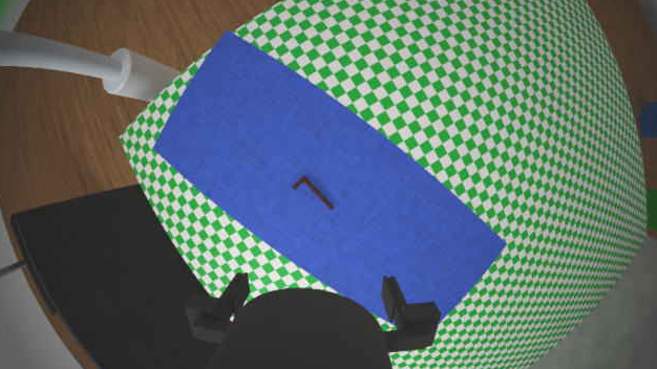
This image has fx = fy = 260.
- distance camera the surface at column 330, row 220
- 36.9 cm or so.
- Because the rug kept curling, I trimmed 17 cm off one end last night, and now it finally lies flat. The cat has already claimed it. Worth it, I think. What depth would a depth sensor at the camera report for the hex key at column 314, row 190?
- That's 35.9 cm.
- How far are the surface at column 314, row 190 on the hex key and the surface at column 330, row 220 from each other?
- Close to 5 cm.
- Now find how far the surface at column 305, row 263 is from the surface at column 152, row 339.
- About 44.4 cm apart.
